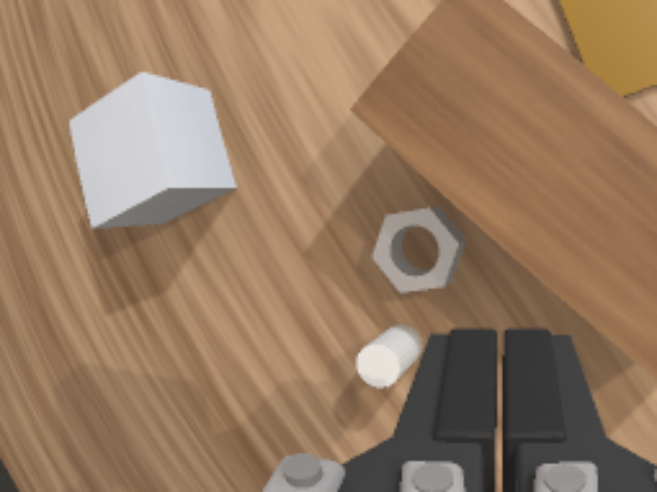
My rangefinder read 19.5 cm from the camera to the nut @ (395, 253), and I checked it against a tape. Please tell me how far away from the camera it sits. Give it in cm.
19.5 centimeters
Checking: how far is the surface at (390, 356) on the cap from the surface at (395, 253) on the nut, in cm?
3.6 centimeters
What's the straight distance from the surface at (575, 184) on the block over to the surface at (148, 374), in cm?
21 centimeters
